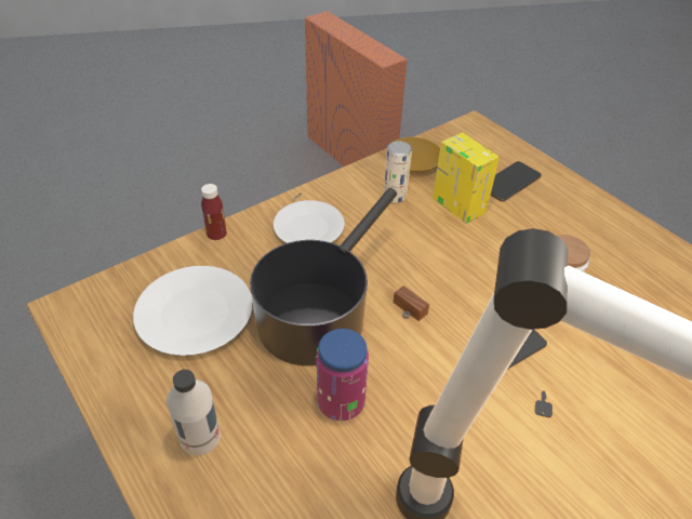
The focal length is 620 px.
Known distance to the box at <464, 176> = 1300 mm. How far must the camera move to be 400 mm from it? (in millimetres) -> 900 mm
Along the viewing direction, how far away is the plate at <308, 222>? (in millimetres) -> 1350 mm
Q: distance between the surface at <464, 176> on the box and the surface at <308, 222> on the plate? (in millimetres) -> 345 mm
